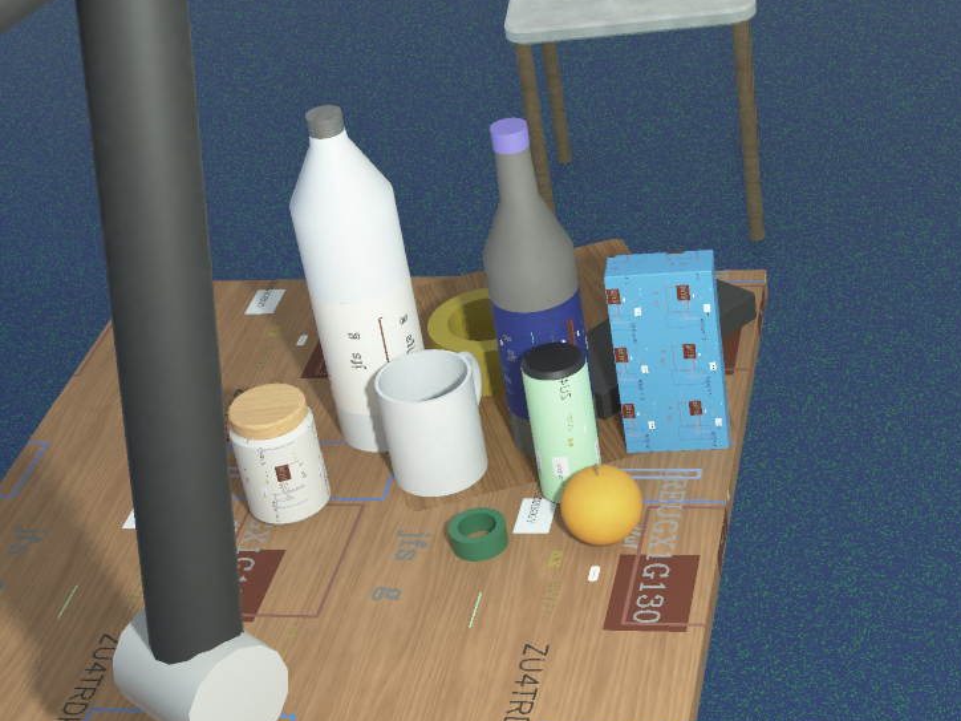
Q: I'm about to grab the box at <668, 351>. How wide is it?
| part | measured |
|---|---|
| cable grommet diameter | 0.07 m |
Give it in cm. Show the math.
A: Depth ≈ 160.4 cm
Endpoints: (614, 357), (721, 347)
Size in the image = √((721 - 614)² + (357 - 347)²) = 107 px
Focal length ≈ 1940 px
True size = depth · size in the image / focal length = 160.4 · 107 / 1940 = 8.8 cm
